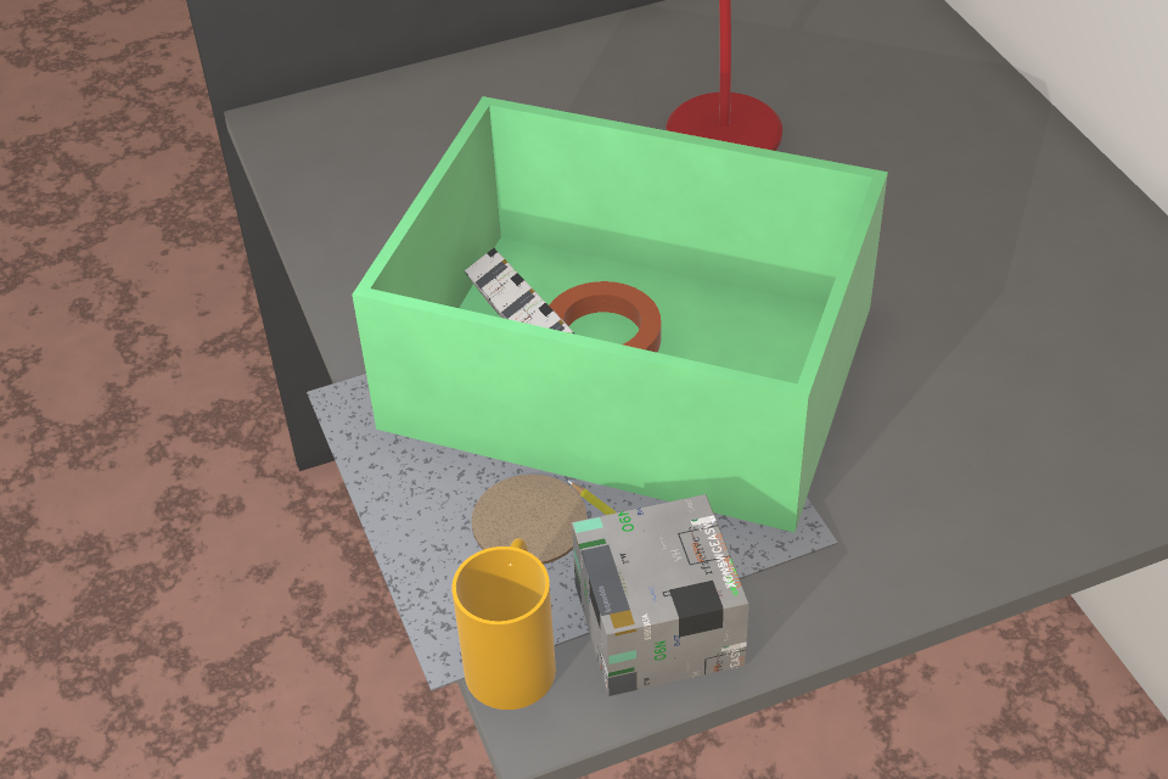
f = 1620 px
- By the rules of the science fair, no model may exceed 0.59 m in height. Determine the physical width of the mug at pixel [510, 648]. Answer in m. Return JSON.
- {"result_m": 0.07}
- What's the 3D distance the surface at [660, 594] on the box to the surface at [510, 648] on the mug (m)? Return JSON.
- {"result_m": 0.12}
